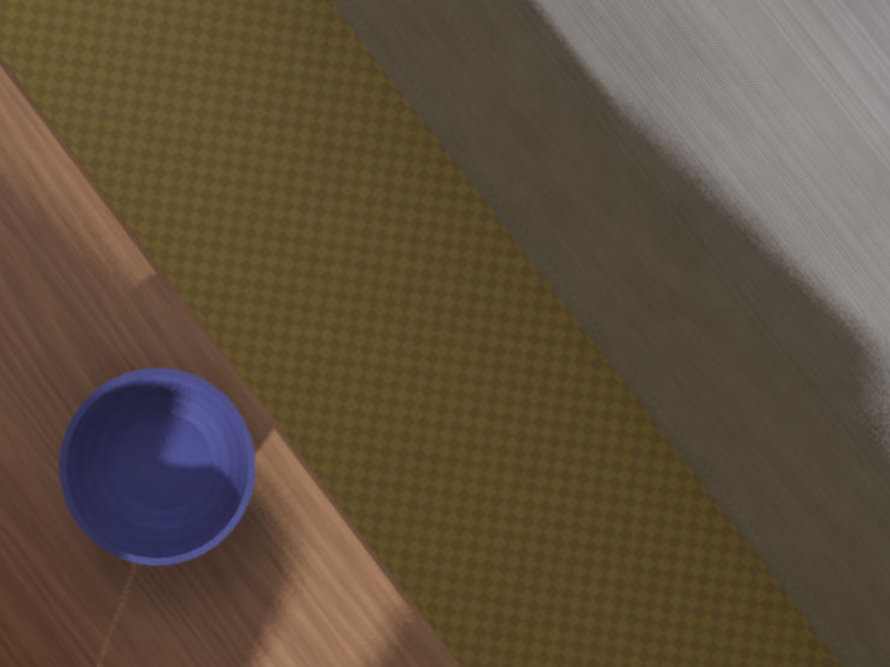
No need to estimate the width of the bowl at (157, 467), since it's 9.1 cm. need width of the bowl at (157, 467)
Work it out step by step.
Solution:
Physical size ≈ 9.1 cm (from the question)
Answer: 9.1 cm
